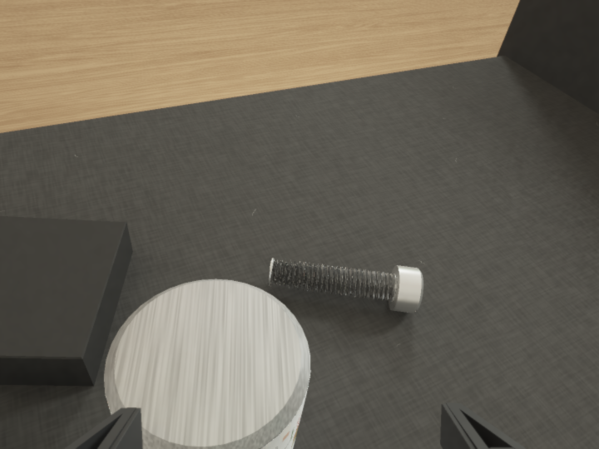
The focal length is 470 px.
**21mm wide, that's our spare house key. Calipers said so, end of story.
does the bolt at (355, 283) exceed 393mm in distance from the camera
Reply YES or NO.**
NO

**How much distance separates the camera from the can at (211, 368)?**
Approximately 167mm

